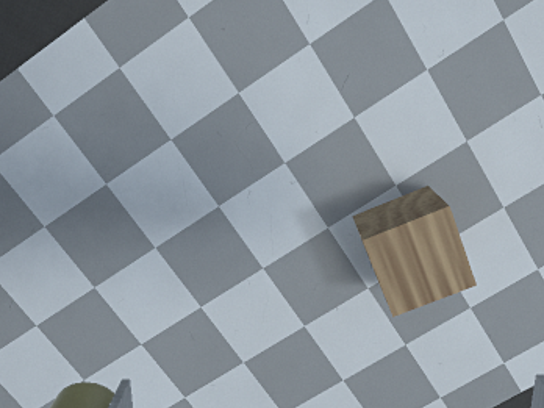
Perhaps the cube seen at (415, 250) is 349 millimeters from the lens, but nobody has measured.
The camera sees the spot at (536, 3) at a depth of 216 millimeters.
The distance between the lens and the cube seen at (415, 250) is 206 millimeters.
